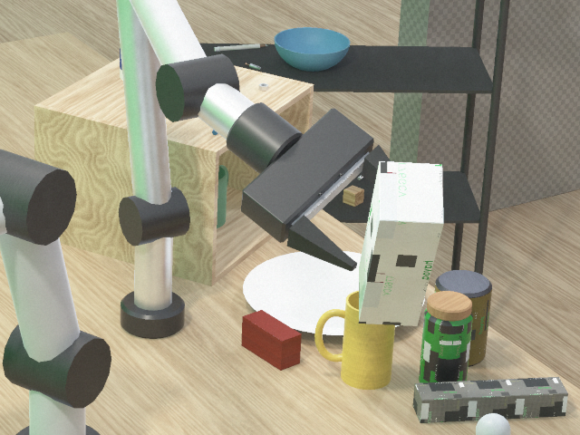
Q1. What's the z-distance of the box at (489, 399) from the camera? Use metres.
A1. 2.47 meters.

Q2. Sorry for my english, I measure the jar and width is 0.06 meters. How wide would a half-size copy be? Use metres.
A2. 0.03 meters.

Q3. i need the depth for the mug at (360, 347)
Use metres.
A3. 2.49 meters.

